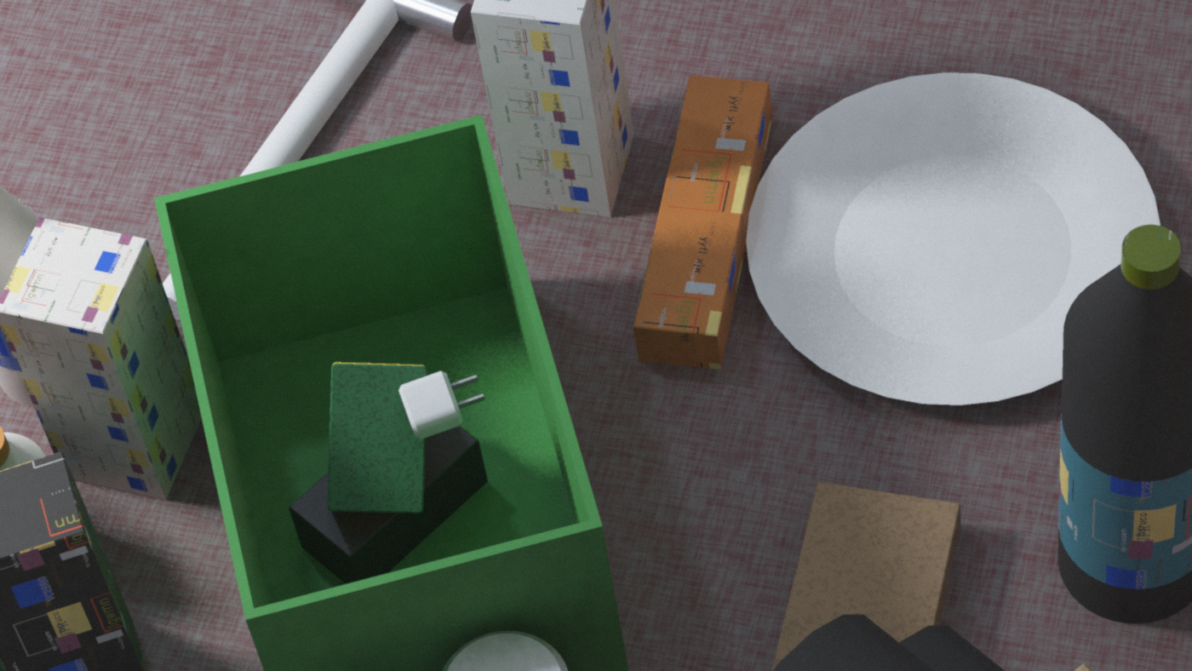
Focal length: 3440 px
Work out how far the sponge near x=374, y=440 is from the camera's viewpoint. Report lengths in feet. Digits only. 6.6
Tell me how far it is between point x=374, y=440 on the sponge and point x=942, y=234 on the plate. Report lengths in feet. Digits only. 1.3
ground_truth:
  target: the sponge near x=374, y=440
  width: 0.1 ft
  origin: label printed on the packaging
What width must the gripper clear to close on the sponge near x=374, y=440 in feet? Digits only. 0.1
